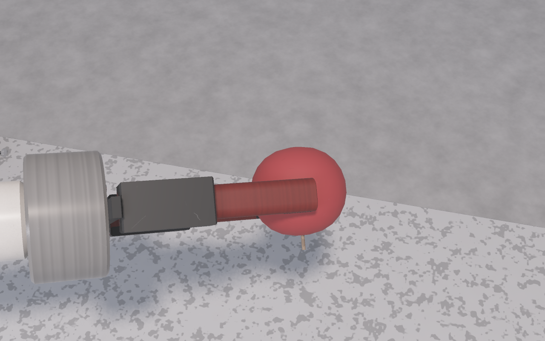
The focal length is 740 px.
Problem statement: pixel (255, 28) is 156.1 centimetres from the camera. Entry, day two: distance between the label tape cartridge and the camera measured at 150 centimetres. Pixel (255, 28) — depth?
156.1 centimetres.
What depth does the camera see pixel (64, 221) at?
~32.4 centimetres.
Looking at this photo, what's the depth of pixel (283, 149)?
~38 centimetres.
